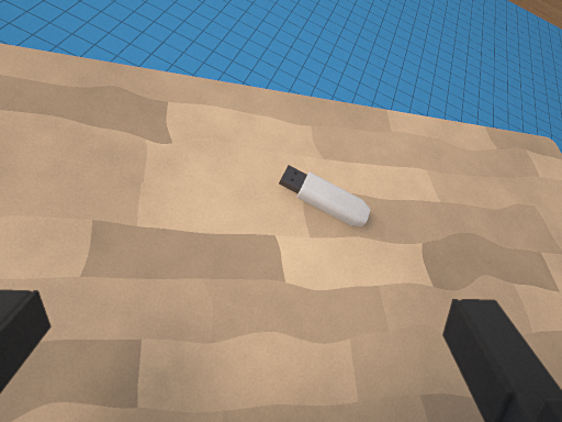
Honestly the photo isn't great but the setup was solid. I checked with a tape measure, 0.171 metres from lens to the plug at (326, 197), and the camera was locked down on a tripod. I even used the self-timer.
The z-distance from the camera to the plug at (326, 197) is 0.171 metres.
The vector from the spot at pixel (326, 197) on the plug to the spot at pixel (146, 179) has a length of 0.078 metres.
